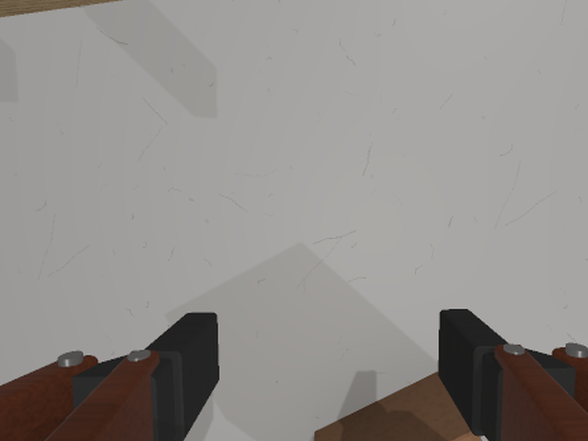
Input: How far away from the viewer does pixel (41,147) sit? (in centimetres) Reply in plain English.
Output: Somewhere near 19.9cm.
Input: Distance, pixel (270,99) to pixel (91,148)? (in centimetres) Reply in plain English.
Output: About 9.5cm, straight-line.
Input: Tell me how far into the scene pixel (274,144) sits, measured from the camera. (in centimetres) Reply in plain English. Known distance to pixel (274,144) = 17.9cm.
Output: 17.9cm from the camera.
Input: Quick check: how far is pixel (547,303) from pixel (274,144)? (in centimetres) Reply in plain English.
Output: I get 16.1cm.
